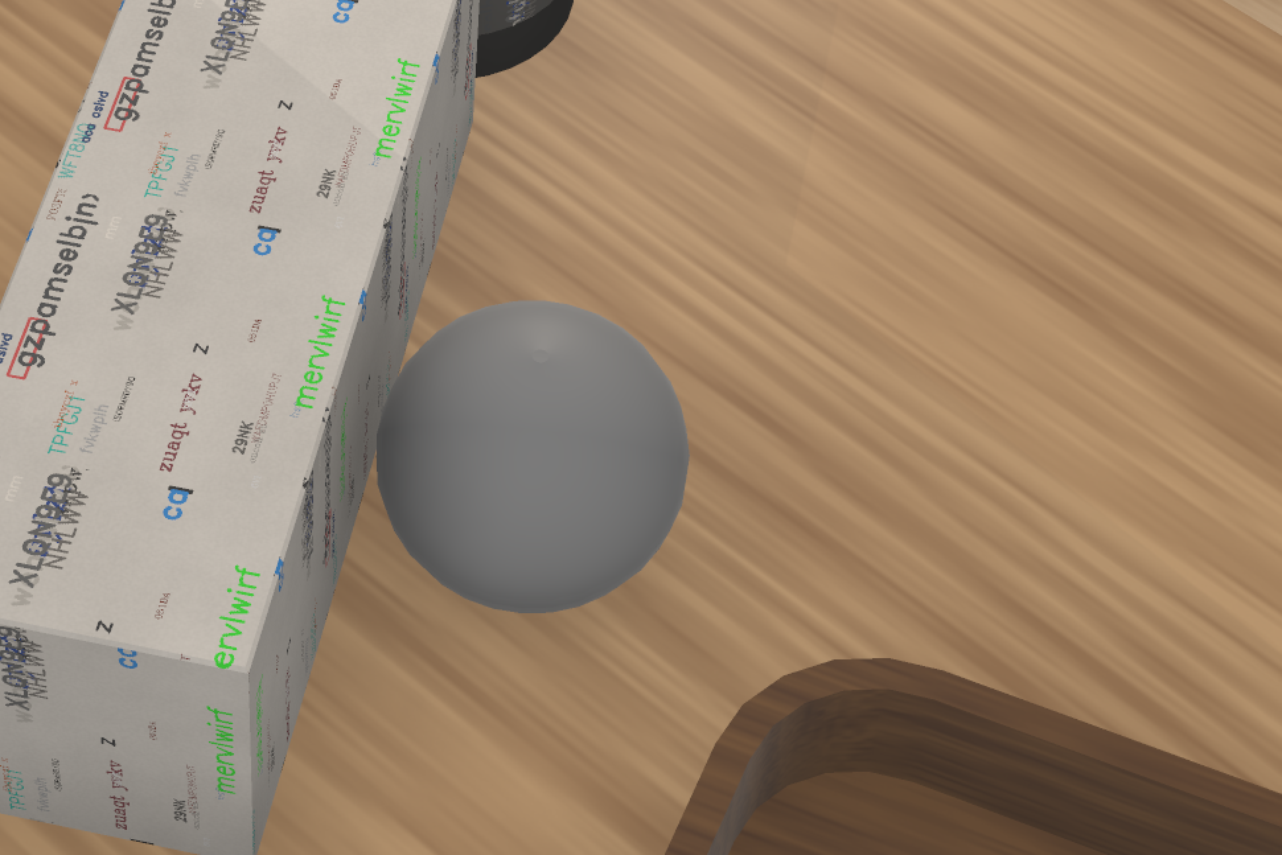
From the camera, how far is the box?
around 0.664m
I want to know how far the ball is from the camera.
around 0.668m
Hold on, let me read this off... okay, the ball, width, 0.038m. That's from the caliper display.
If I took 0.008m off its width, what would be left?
0.03m
